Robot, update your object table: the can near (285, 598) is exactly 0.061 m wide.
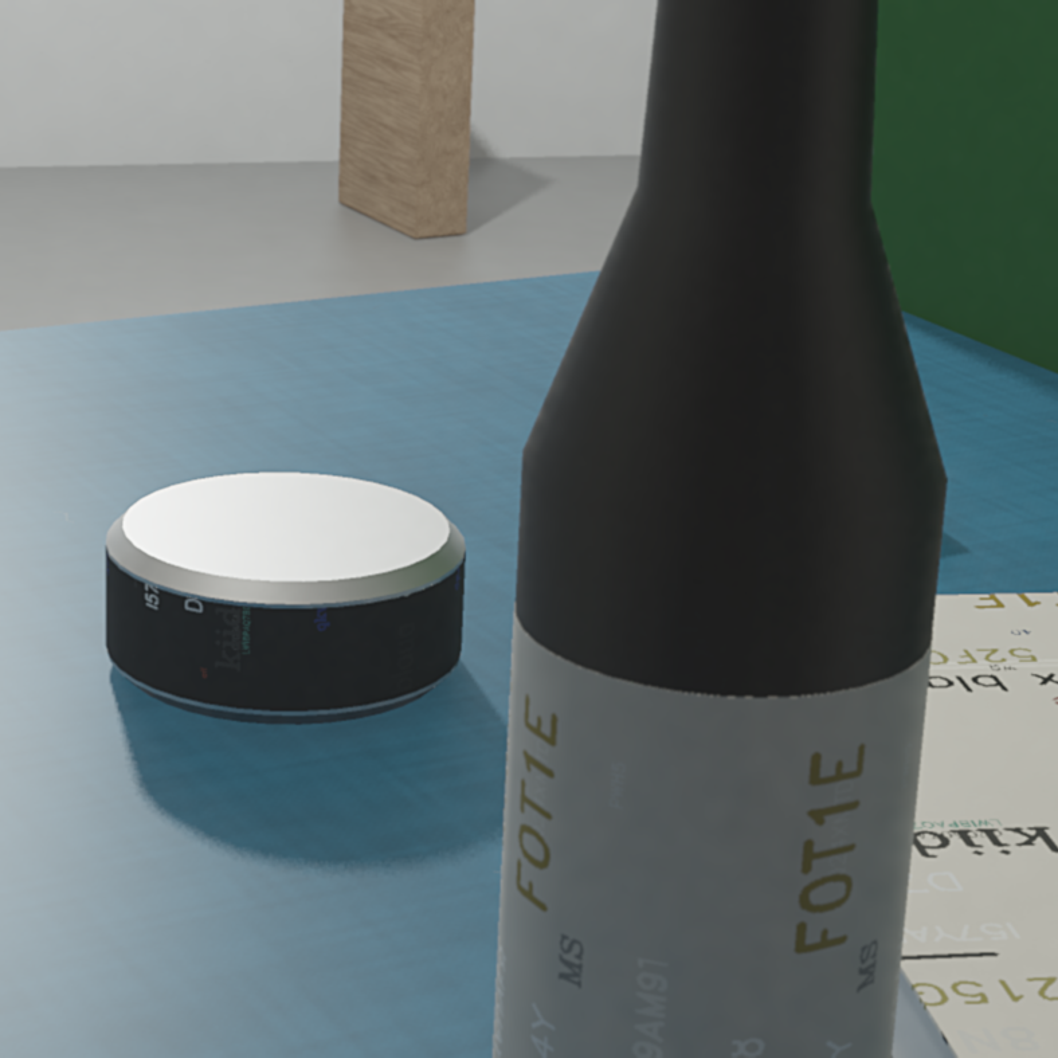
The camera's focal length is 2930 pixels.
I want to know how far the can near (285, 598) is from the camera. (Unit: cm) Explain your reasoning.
True size = 6.1 cm (your figure)
Edges: (106, 598), (463, 598)
Apparent size = 463 − 106 = 357 px
Distance from the camera = focal length × true size / apparent size = 2930 × 6.1 / 357 = 50.1 cm
